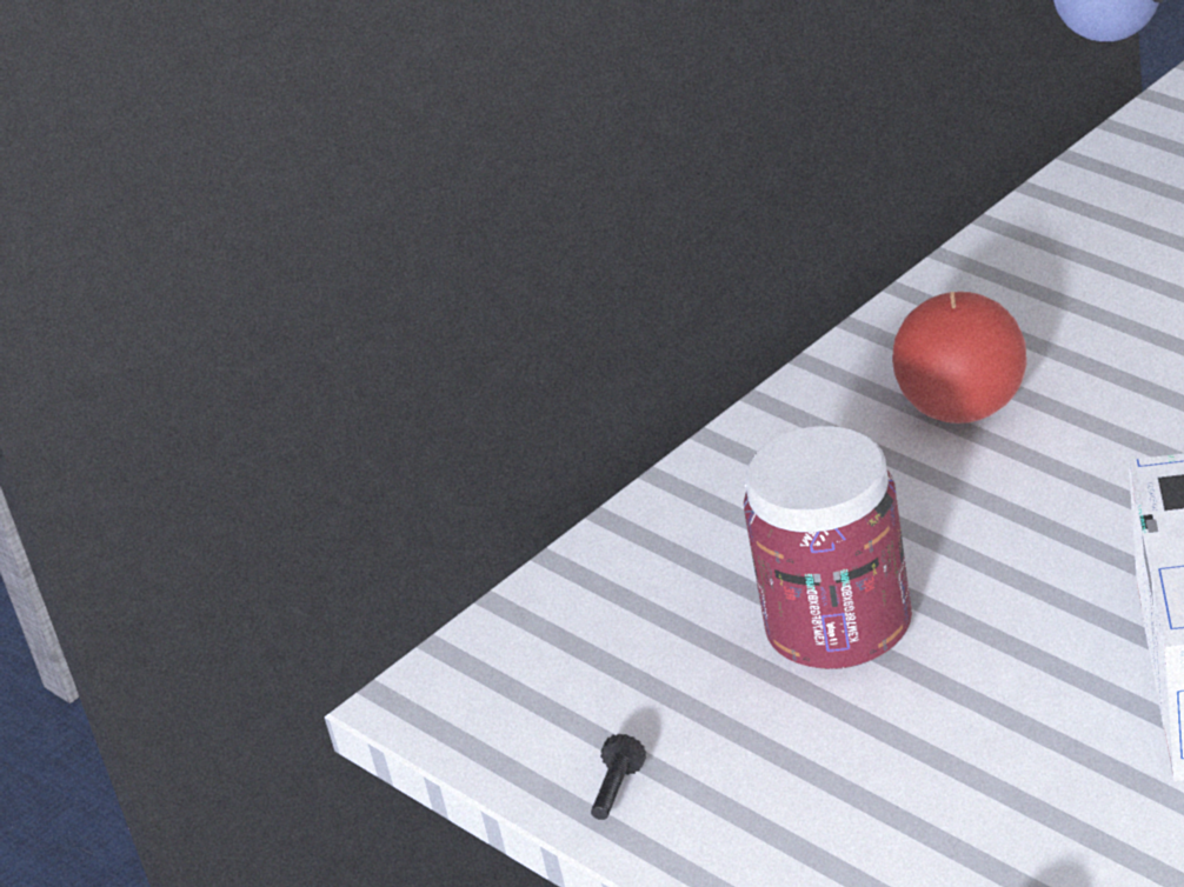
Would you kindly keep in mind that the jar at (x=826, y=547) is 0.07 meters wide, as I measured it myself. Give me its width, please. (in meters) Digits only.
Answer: 0.07
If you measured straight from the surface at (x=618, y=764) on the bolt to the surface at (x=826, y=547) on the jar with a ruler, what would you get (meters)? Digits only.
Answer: 0.14
